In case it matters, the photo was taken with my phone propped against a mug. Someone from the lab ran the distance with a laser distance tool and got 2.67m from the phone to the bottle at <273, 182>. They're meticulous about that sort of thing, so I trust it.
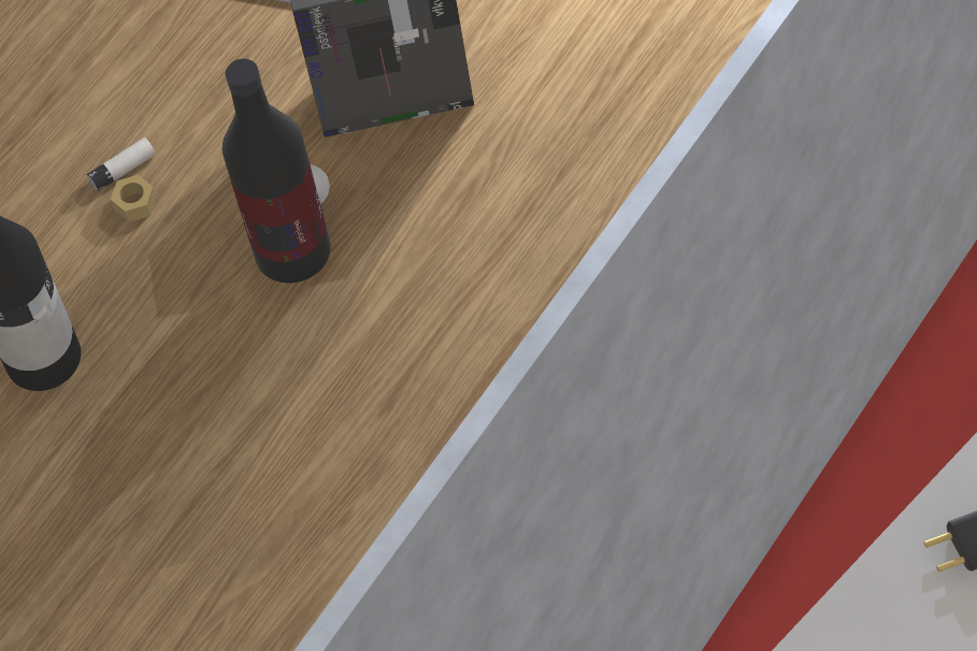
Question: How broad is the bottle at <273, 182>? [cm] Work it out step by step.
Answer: Distance from the camera ≈ 267.0 cm (your figure)
Opposite edges: (232, 180), (307, 160)
Span in the image = √((307 - 232)² + (180 - 160)²) = 78 px
Focal length ≈ 2880 px
Actual span = distance from the camera · span in the image / focal length = 267.0 · 78 / 2880 = 7.2 cm
